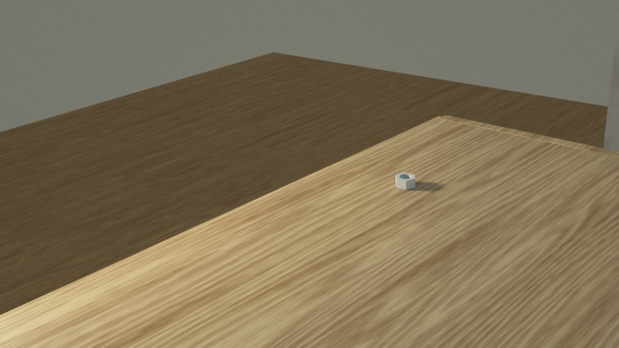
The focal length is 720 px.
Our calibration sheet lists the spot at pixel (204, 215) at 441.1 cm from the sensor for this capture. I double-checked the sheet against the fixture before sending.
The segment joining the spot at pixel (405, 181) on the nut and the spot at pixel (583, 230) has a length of 14.7 cm.
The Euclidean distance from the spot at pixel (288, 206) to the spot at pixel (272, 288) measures 12.6 cm.
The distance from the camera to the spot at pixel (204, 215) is 441.1 cm.
